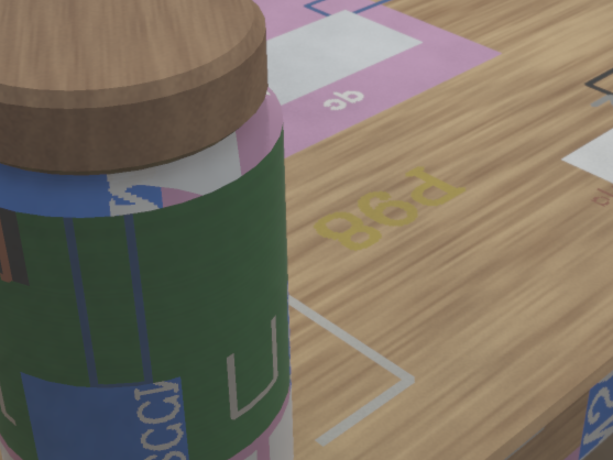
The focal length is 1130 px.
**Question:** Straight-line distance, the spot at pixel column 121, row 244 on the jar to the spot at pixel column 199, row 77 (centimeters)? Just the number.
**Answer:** 3

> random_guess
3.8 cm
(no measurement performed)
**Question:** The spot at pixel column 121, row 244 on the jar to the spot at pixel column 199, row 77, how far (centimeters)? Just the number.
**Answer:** 3

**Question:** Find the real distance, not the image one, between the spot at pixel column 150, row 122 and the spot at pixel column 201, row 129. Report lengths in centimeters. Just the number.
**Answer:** 0.9

